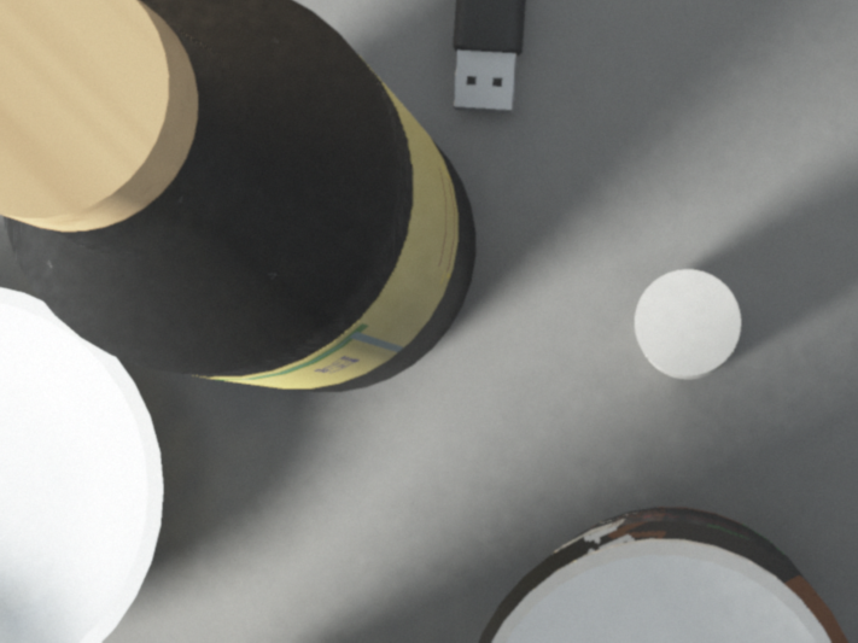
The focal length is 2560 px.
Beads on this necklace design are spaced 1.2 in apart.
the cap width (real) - 0.8 in
